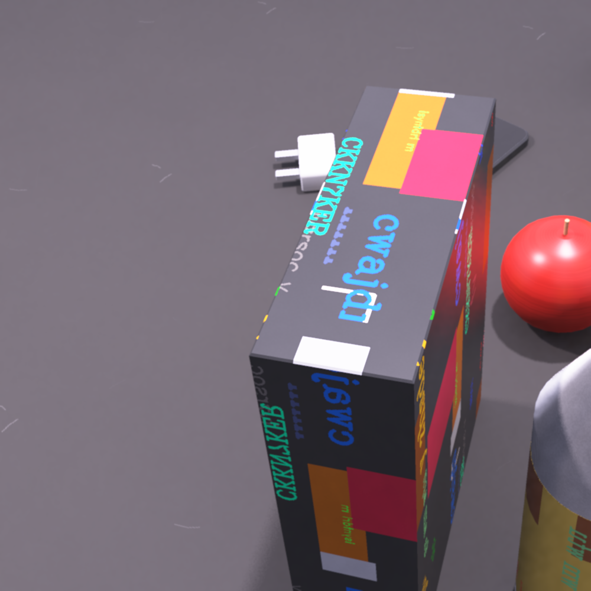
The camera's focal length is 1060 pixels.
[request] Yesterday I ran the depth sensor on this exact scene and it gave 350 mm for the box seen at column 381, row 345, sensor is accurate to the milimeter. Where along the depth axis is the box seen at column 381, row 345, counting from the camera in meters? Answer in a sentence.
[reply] The stated value is 0.35 m.
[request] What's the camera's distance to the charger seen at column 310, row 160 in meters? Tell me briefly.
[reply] 0.715 m from the camera.
